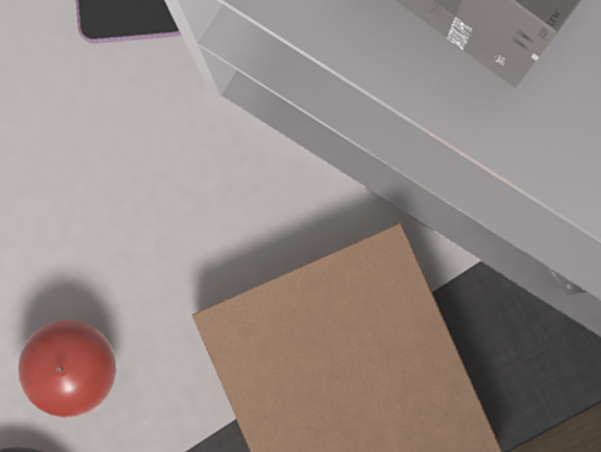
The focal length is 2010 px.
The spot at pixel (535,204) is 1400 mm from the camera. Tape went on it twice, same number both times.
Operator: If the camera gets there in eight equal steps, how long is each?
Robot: 175 mm
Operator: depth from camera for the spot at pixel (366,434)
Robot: ~1660 mm
